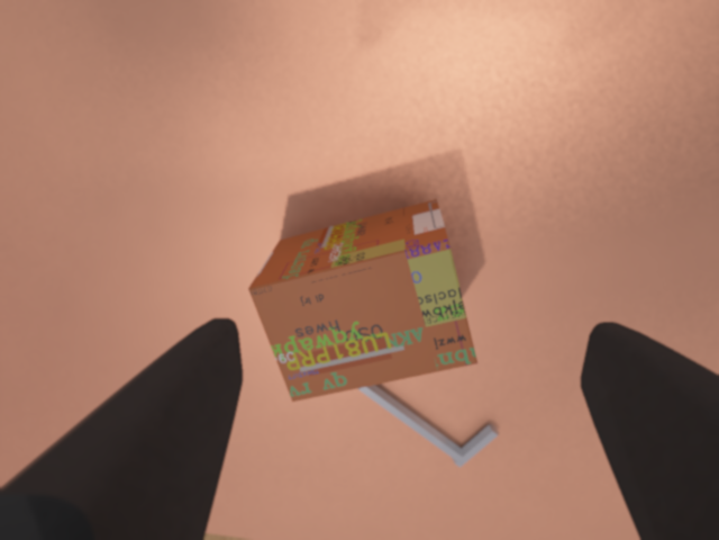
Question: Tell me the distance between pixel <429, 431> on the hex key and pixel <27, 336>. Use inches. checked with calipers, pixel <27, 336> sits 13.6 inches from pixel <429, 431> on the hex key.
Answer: 13.6 inches

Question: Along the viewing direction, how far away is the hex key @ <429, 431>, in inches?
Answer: 17.4 inches

